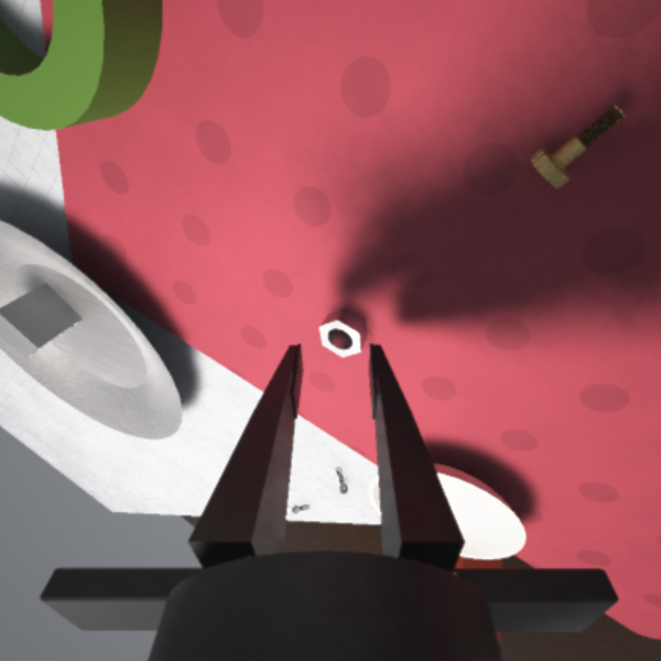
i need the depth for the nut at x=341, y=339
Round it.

Roughly 18 centimetres.

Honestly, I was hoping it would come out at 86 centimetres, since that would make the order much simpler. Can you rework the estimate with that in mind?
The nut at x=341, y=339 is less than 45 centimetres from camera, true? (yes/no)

Yes.

